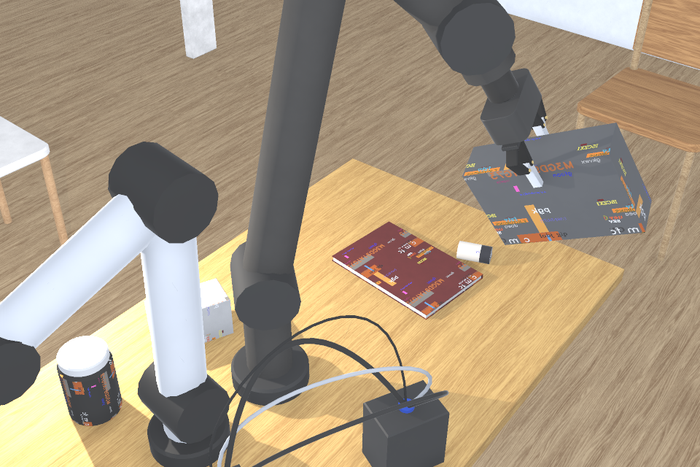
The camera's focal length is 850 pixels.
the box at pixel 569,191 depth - 1.156 m.
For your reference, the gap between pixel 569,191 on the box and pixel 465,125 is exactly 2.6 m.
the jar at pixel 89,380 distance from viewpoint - 1.206 m.
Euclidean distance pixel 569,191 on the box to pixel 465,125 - 2.6 m.
